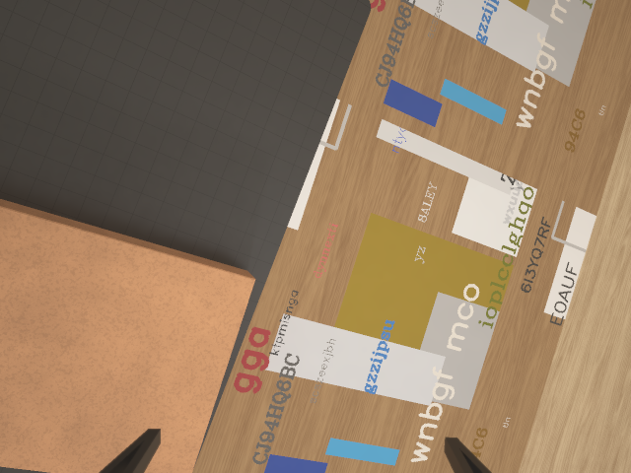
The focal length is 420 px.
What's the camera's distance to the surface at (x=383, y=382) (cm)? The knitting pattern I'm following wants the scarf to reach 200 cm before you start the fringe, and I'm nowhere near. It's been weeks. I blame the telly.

about 41.6 cm

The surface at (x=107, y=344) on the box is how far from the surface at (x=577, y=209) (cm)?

about 49.2 cm

